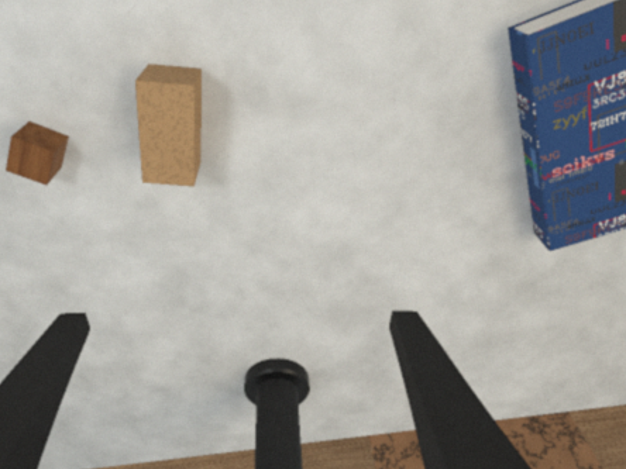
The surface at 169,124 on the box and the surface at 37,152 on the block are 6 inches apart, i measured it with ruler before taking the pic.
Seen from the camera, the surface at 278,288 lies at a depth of 25 inches.
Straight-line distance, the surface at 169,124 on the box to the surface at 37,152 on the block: 6 inches.
